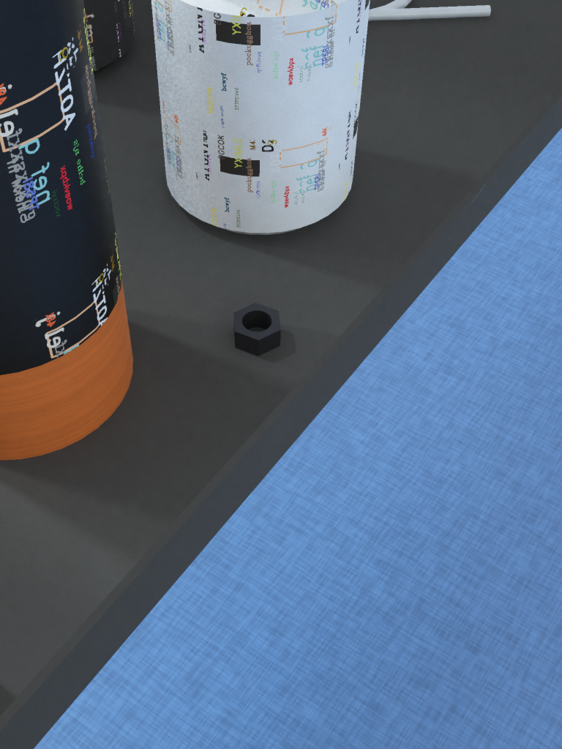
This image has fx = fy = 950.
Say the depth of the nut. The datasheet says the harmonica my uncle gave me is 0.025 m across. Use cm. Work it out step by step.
Physical span ≈ 1.6 cm
Edges: (234, 330), (280, 328)
Apparent span = √((280 - 234)² + (330 - 328)²) = 46 px
Depth = focal length · physical span / apparent span = 950 · 1.6 / 46 = 33.0 cm
